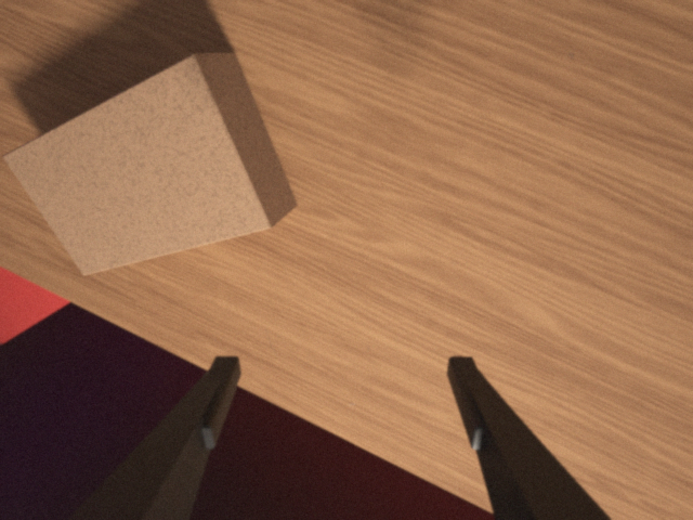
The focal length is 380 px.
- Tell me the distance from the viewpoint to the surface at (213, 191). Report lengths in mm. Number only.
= 199
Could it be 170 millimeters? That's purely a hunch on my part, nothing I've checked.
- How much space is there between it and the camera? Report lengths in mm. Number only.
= 199
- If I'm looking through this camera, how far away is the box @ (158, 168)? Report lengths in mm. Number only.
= 203
